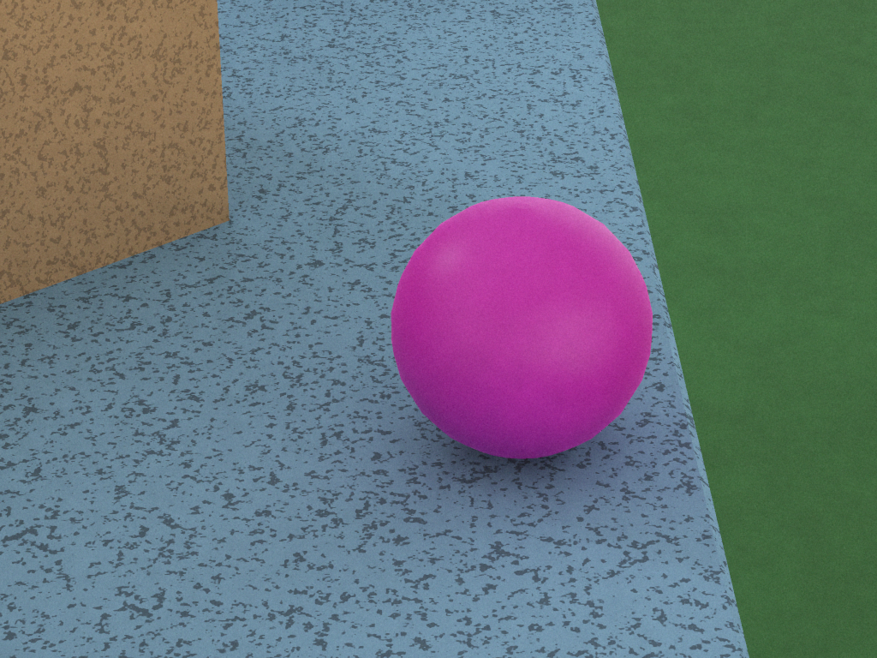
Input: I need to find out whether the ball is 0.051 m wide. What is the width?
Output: Roughly 0.055 m
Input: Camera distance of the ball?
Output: Roughly 0.441 m
